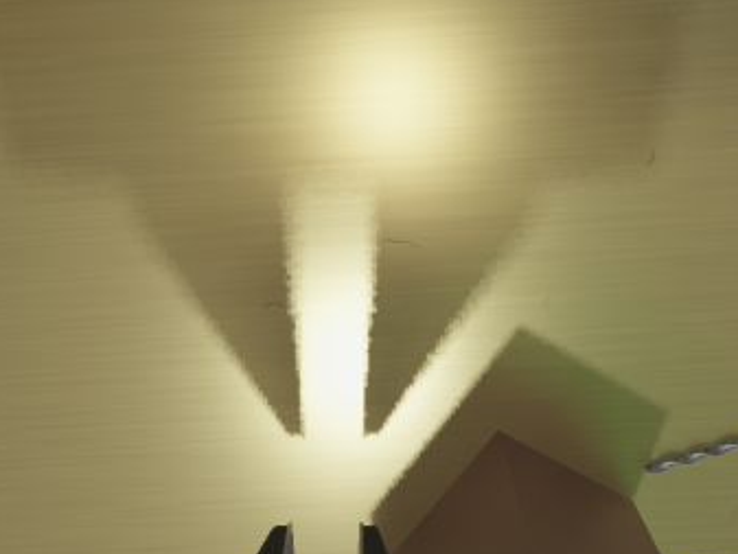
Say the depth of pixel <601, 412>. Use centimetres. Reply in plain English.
Its depth is about 16.2 cm.
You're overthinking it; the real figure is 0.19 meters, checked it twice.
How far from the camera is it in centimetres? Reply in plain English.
The camera is 19 cm from pixel <601, 412>.
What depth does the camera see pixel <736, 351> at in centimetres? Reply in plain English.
18.2 cm.
